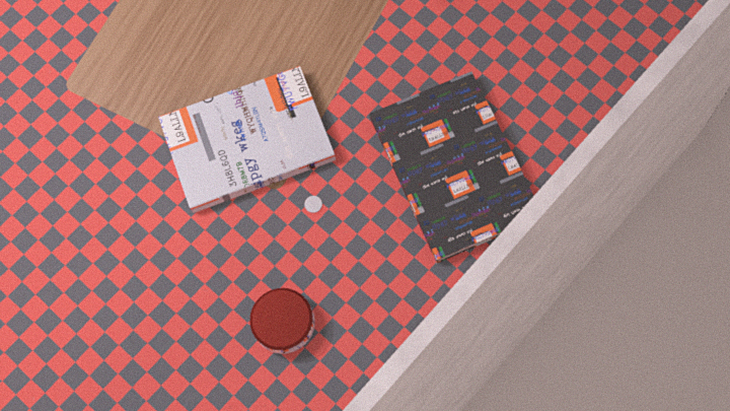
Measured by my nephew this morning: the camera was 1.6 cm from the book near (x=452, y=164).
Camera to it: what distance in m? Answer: Roughly 1.57 metres. The 1.6 cm figure must have the wrong number or unit.
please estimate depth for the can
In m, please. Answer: 1.49 metres
